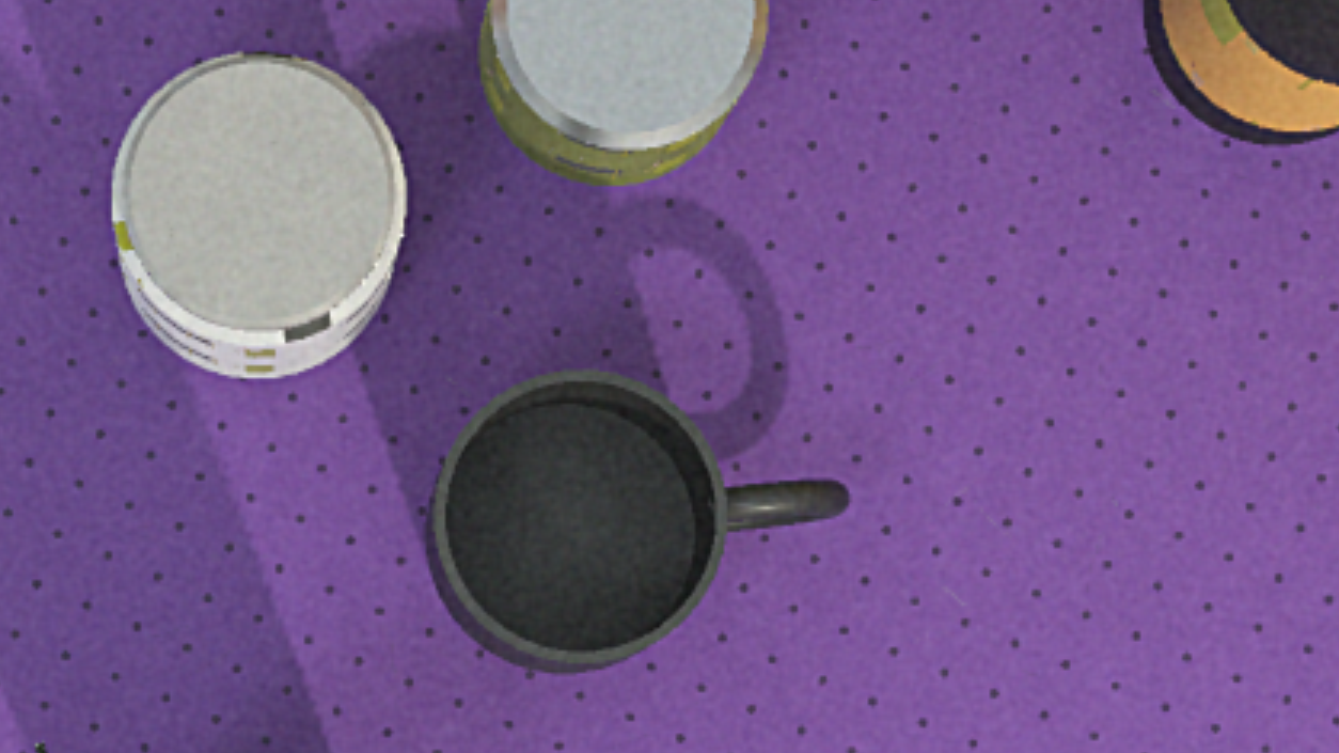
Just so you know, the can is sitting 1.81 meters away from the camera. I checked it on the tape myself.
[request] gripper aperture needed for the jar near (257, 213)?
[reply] 0.07 meters
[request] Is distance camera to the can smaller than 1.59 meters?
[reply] no
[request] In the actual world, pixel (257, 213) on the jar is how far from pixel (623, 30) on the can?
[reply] 0.11 meters
